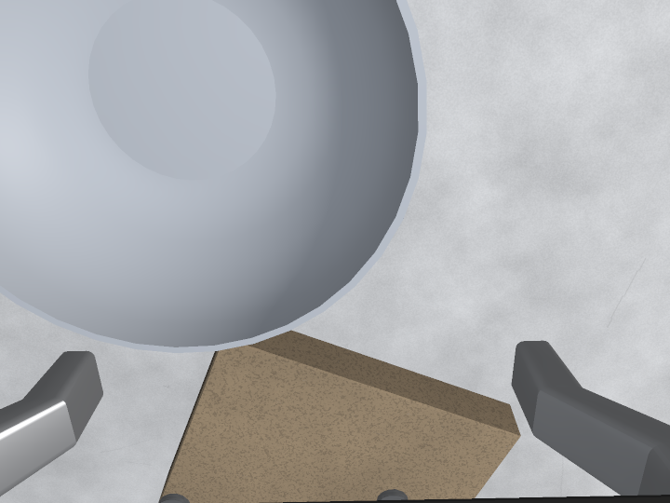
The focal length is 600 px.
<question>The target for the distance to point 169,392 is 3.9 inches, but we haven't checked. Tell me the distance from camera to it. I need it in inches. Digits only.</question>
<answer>13.2</answer>
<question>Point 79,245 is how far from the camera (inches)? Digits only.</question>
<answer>10.4</answer>
